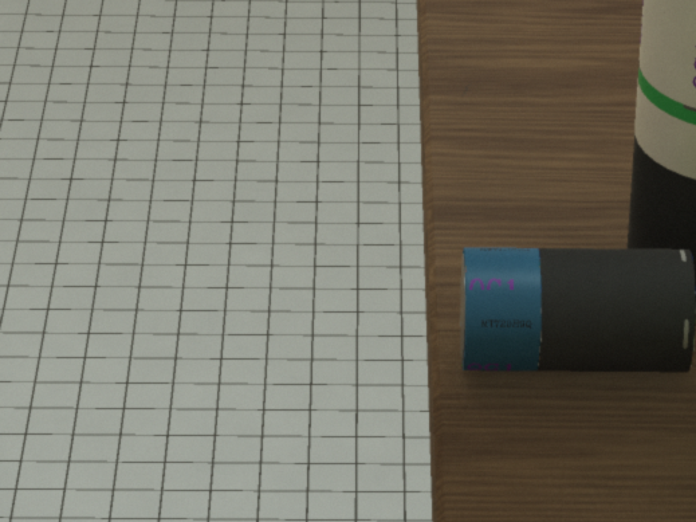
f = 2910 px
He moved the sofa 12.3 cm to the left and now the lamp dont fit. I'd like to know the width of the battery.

3.2 cm

